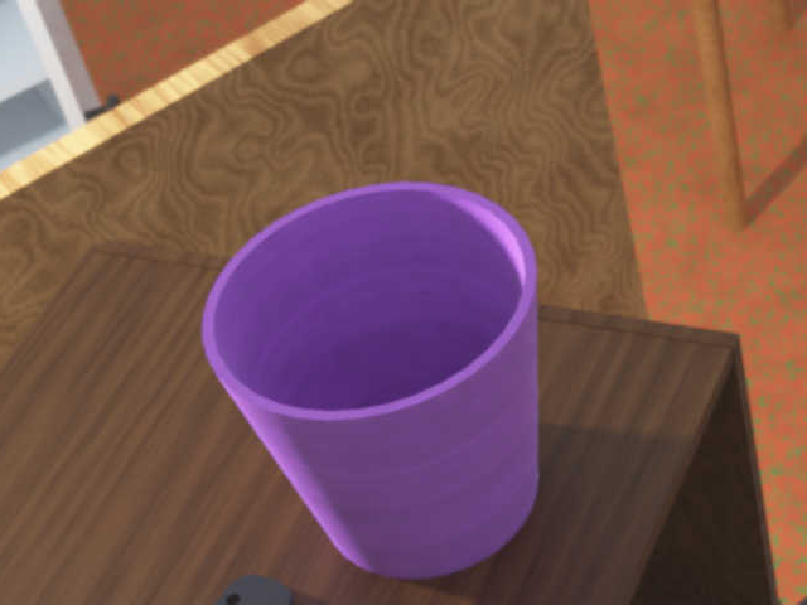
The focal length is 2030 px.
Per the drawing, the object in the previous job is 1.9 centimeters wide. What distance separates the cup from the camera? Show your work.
True size ≈ 8.1 cm
Endpoints: (222, 382), (536, 379)
Size in pixels = √((536 - 222)² + (382 - 379)²) = 314 px
Depth = focal length × true size / size in pixels = 2030 × 8.1 / 314 = 52.4 cm
